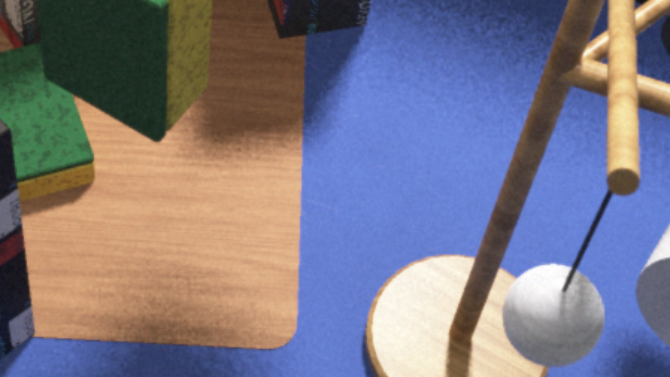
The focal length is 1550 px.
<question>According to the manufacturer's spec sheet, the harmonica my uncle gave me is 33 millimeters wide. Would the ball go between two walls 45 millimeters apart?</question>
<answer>yep</answer>
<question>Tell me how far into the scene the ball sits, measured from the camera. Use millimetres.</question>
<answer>around 473 millimeters</answer>
